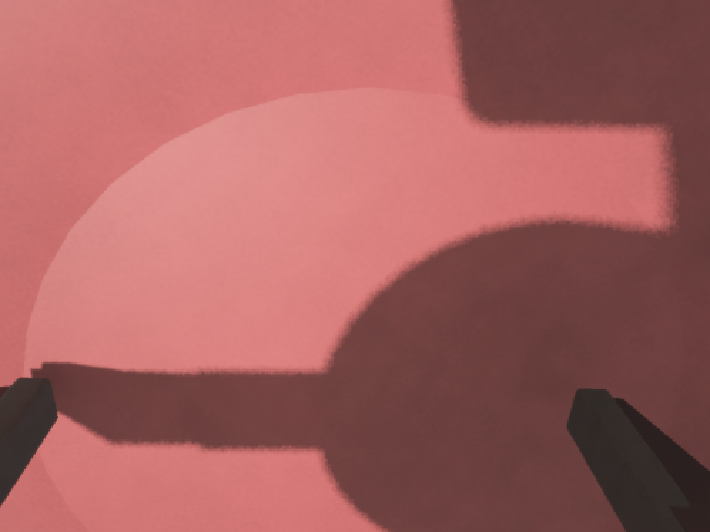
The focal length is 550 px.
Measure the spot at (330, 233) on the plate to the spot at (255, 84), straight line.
0.029 m
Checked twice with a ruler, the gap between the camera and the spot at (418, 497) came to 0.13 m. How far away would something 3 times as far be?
0.39 m
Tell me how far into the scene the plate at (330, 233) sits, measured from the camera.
0.101 m
